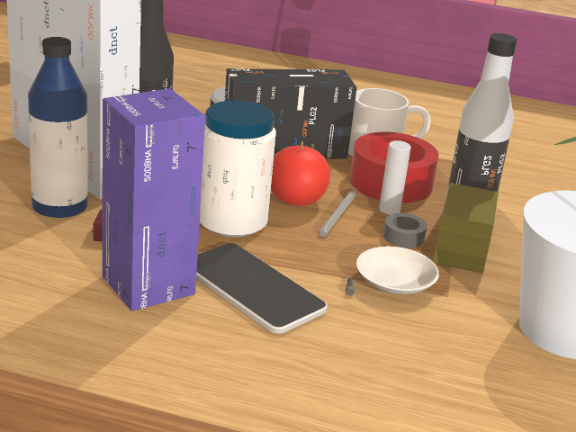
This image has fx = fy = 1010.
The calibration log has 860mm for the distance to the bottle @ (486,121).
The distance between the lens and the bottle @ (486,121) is 860mm.
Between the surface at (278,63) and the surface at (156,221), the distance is 554mm.
